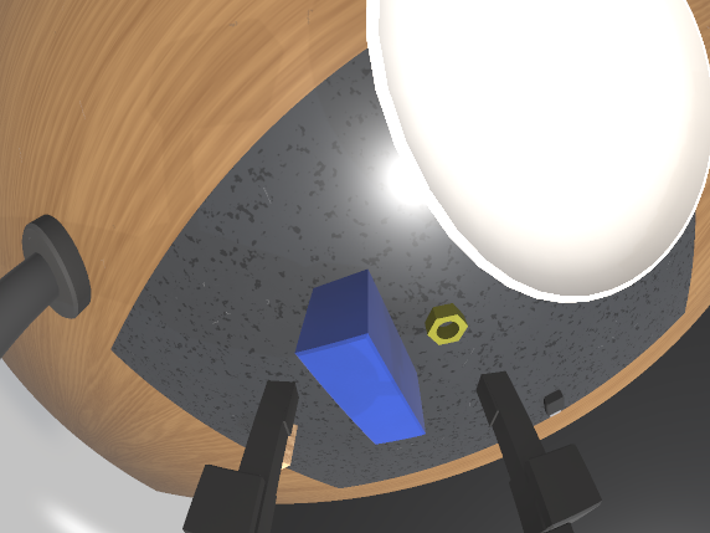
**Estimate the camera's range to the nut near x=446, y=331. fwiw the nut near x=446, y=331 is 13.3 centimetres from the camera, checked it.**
13.3 centimetres.

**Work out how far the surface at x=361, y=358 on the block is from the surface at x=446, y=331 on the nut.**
6.1 centimetres.

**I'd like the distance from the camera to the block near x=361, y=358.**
9 centimetres.

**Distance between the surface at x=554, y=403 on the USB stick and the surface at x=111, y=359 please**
38.1 centimetres.

